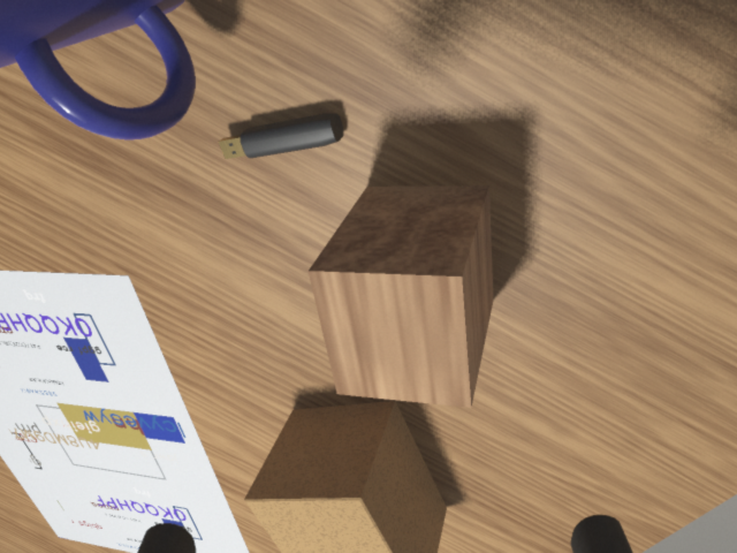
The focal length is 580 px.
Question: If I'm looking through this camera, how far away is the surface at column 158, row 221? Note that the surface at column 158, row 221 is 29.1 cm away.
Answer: 29.1 cm

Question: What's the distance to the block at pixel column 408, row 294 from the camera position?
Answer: 18.6 cm

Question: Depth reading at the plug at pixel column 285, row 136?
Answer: 23 cm

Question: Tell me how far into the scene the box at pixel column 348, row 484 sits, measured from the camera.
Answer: 27.2 cm

